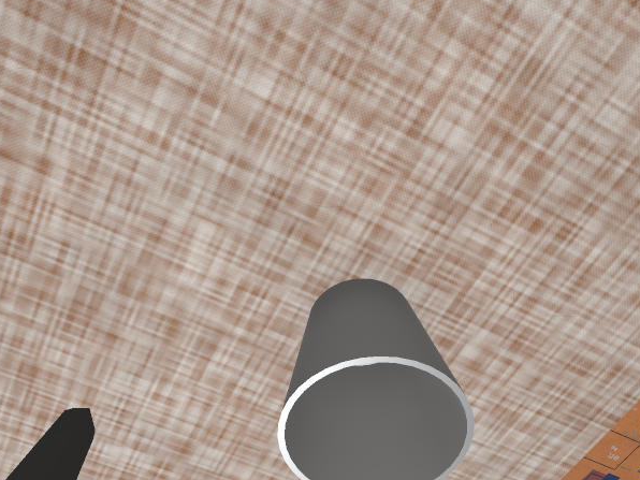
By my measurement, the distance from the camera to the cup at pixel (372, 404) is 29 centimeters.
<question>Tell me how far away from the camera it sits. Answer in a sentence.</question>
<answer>In camera coordinates, the cup at pixel (372, 404) has a depth of 29 centimeters.</answer>
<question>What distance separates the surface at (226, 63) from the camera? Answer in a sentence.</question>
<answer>The camera sees the surface at (226, 63) at a depth of 24.2 centimeters.</answer>
